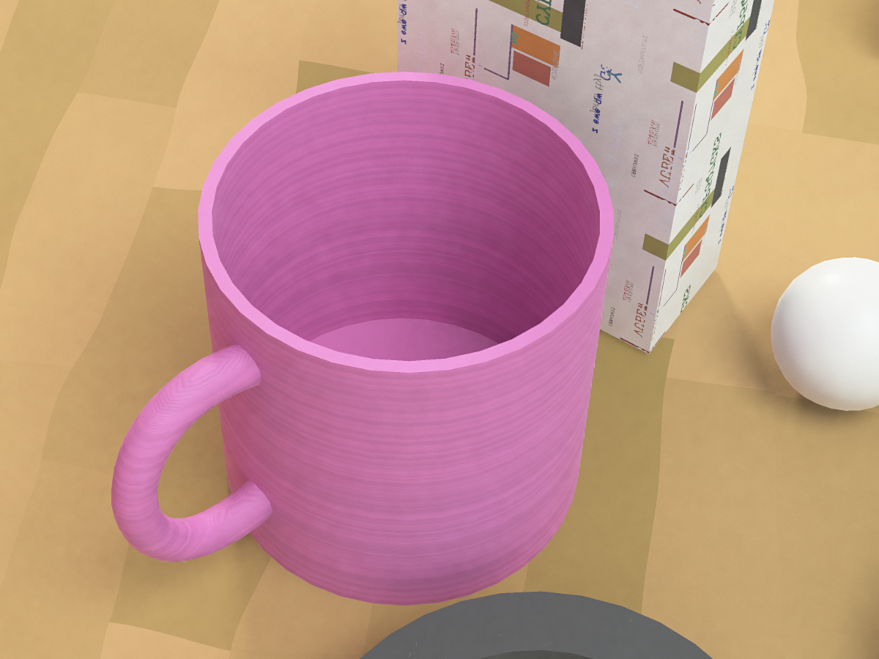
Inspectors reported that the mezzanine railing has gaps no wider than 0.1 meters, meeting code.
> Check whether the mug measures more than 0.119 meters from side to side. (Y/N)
N
